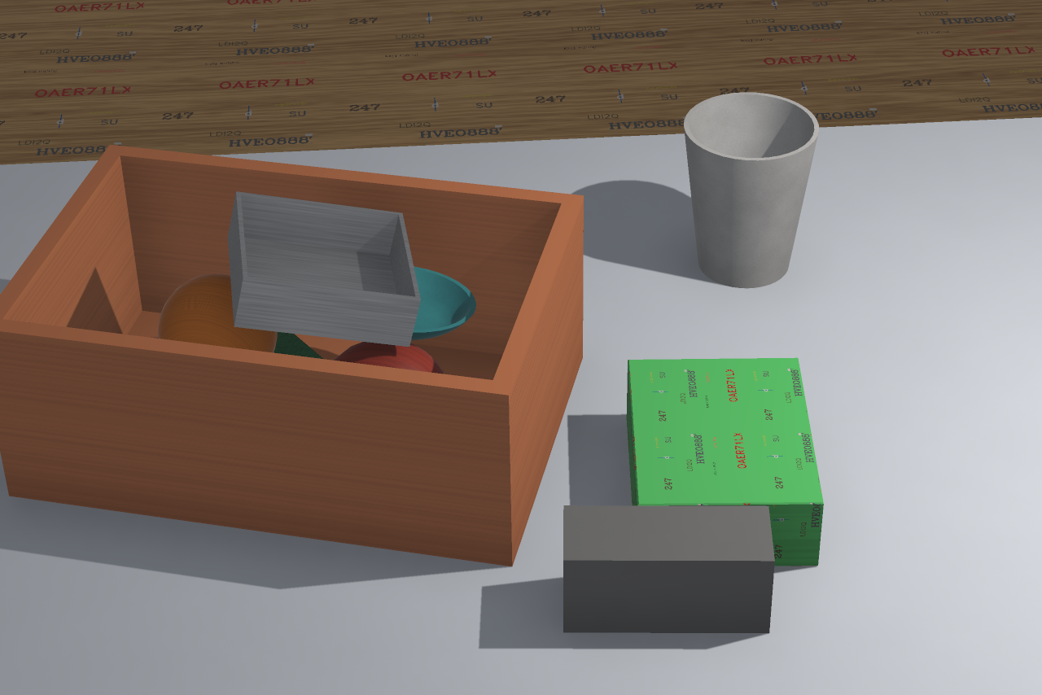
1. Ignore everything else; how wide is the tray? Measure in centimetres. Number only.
10.8
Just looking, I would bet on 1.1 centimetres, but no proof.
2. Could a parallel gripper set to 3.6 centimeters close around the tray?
no
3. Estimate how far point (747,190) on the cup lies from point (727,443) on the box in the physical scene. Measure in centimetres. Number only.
21.5
